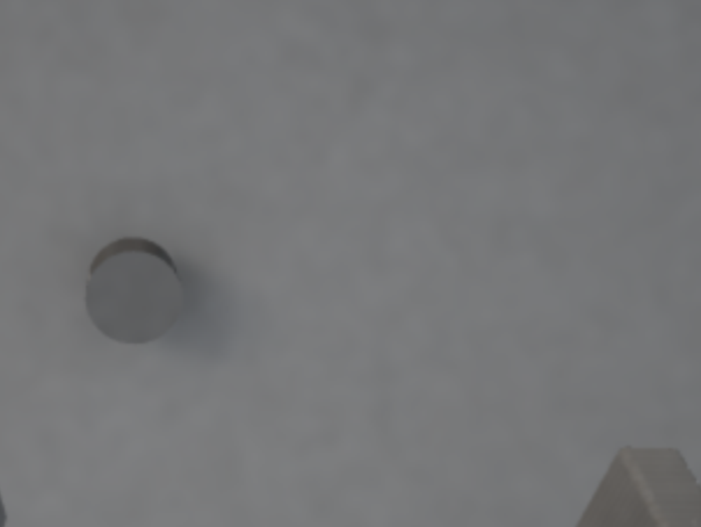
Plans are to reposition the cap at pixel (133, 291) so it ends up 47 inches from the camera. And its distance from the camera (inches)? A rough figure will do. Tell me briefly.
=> Measured from the camera, the cap at pixel (133, 291) is 8 inches away.
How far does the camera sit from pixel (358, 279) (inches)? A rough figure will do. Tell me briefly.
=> Pixel (358, 279) sits 10 inches from the camera.
